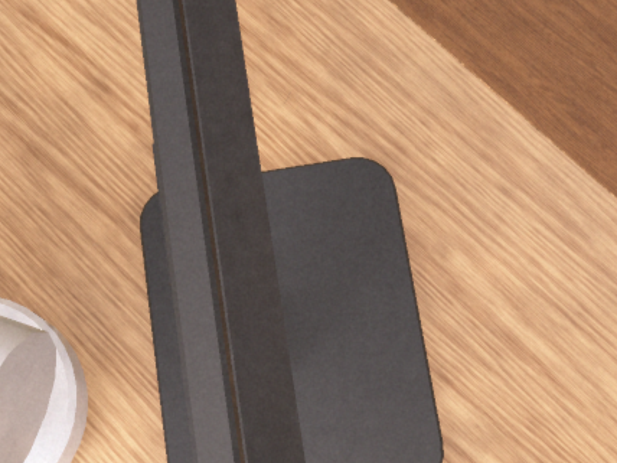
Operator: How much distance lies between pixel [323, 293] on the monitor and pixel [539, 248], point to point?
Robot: About 0.146 m.
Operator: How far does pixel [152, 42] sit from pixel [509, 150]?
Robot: 0.506 m or so.
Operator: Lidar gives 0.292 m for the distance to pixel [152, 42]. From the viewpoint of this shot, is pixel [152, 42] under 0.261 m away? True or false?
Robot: False.
